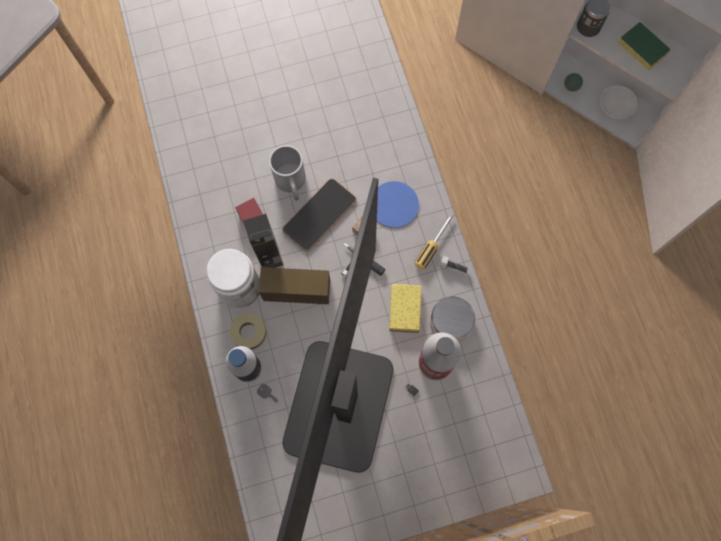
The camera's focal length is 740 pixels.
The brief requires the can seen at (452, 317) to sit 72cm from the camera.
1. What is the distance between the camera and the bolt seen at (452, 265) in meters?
1.45
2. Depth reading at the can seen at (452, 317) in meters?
1.41
